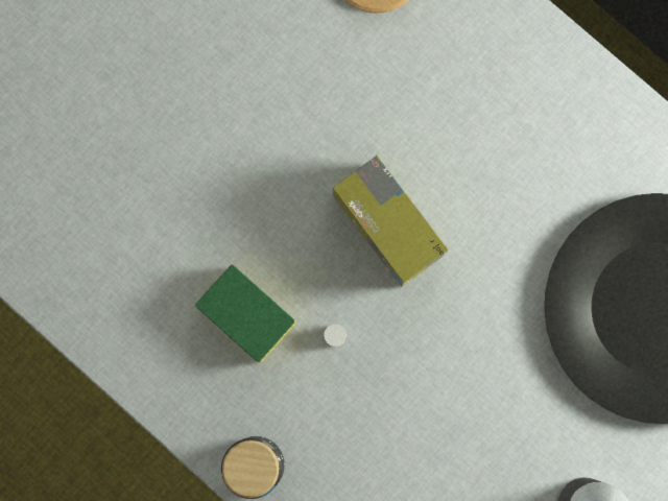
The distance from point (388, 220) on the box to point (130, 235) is 1 foot.
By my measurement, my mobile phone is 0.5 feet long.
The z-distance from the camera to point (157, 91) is 5.7 feet.
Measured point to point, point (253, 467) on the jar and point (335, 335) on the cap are 0.6 feet apart.
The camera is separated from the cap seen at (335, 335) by 5.6 feet.
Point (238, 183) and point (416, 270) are 0.8 feet apart.
